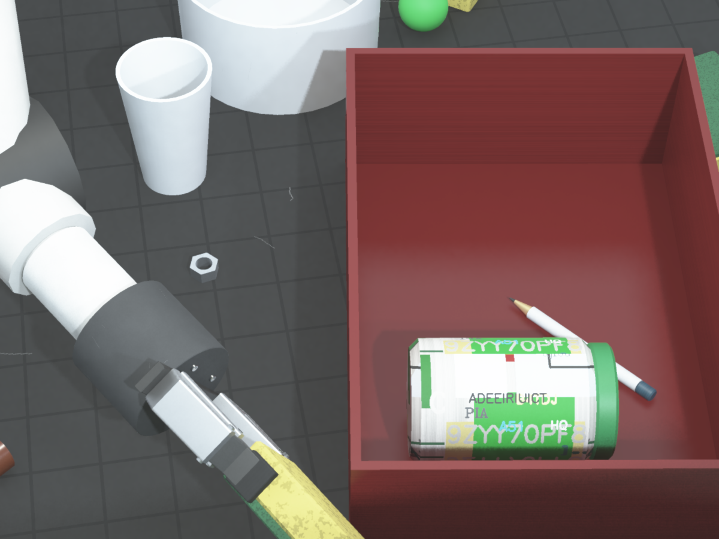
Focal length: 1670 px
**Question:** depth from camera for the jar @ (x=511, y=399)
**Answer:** Around 108.6 centimeters

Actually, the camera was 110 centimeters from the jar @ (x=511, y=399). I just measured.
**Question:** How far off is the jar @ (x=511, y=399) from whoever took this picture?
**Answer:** 110 centimeters

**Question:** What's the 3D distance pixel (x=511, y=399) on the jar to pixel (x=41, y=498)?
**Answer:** Around 32.8 centimeters

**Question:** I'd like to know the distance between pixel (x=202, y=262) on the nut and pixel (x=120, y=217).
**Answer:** Around 8.5 centimeters

